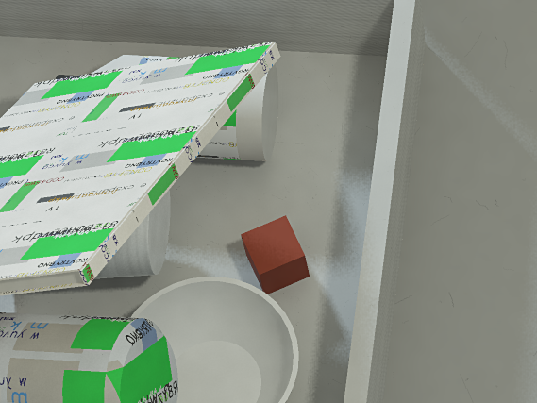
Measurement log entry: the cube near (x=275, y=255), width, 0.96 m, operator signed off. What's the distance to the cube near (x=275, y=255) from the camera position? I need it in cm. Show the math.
0.96 m can't be right, so I'll go by the picture.
Actual size: about 2.9 cm
Edges: (251, 265), (299, 245)
Size in pixels = sqrt((299 - 251)^2 + (265 - 245)^2) = 52 px
Focal length: about 2470 px
Depth = focal length * actual size / size in pixels = 2470 * 2.9 / 52 = 137.8 cm
